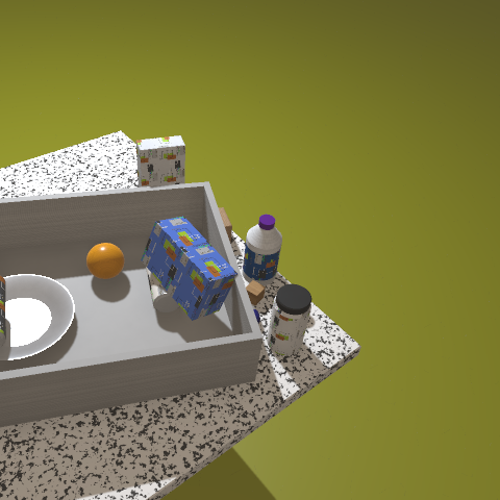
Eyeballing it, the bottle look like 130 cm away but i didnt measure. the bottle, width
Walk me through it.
Distance ~ 109.1 cm
Opposite edges: (245, 246), (280, 252)
Size in the image = sqrt((280 - 245)**2 + (252 - 246)**2) = 36 px
Focal length ~ 580 px
Actual size = distance * size in the image / focal length = 109.1 * 36 / 580 = 6.8 cm
